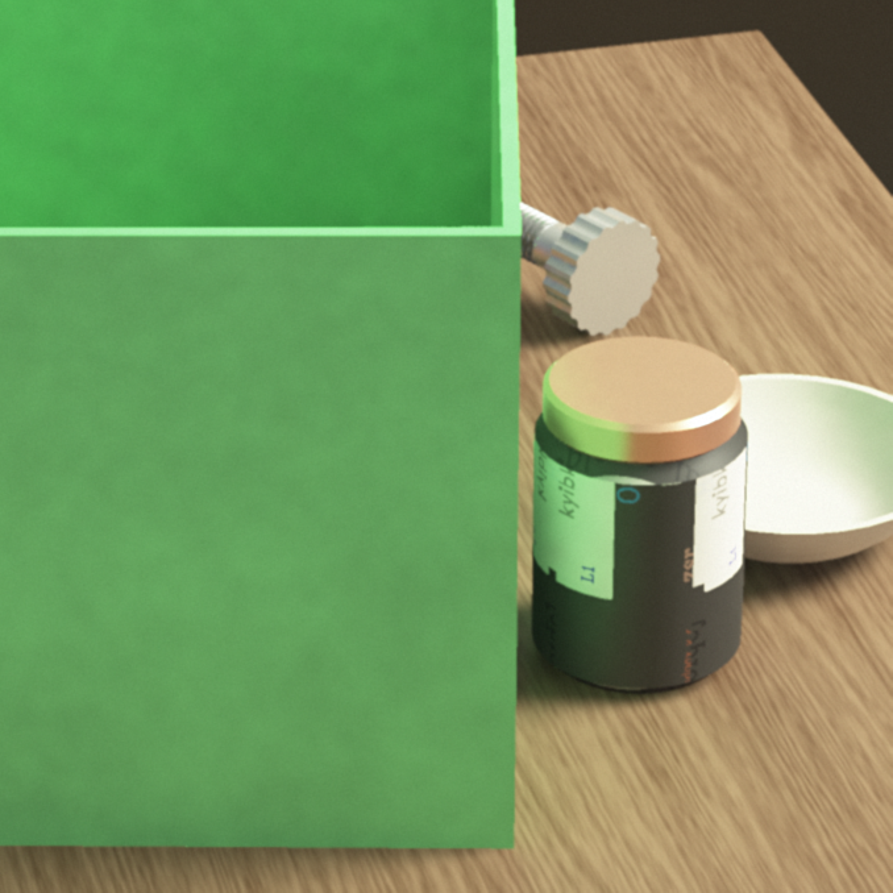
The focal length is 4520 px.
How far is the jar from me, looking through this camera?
Approx. 4.9ft.

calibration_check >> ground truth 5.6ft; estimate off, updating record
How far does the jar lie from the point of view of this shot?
5.6ft.

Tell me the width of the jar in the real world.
Approx. 0.3ft.

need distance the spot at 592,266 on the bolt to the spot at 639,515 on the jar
Approx. 1ft.

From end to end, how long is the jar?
Approx. 0.5ft.

